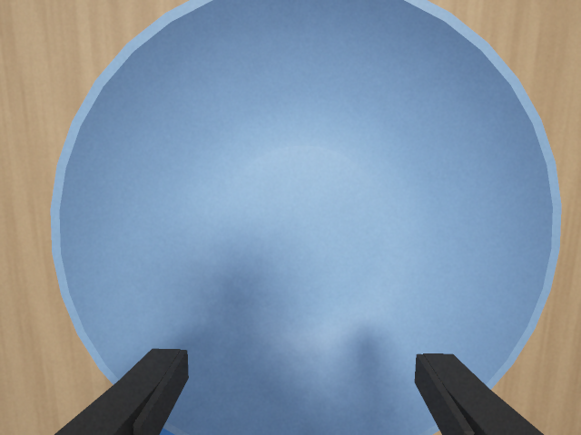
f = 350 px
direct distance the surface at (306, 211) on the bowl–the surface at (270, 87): 2.1 inches
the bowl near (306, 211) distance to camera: 6.1 inches
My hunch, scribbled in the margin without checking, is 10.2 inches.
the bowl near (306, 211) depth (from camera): 6.1 inches
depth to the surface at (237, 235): 6.2 inches
